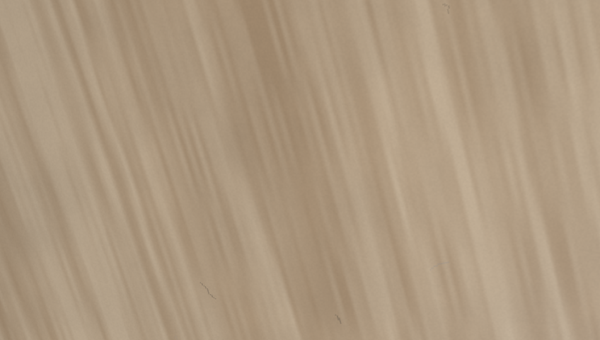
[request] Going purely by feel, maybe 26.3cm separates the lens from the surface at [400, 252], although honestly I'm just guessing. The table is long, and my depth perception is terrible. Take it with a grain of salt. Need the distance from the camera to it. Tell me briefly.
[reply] The z-distance from the camera to the surface at [400, 252] is 15.2cm.
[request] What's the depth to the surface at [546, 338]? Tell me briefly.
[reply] The depth of the surface at [546, 338] is 14.8cm.
